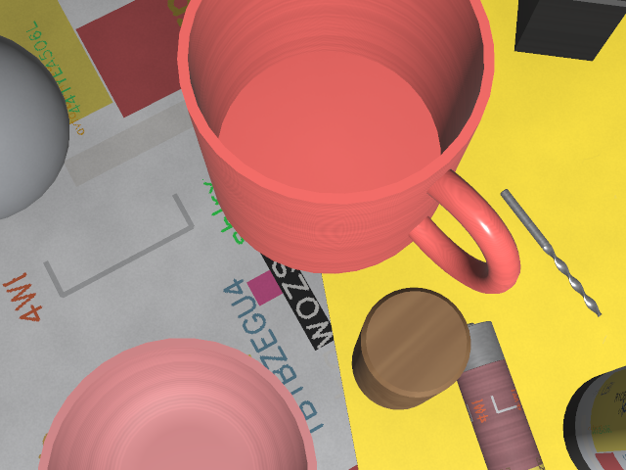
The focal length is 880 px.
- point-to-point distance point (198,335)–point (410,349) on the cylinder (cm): 9.2
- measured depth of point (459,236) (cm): 33
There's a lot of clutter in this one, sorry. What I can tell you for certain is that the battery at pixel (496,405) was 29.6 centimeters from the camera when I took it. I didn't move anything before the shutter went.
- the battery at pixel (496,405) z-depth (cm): 29.6
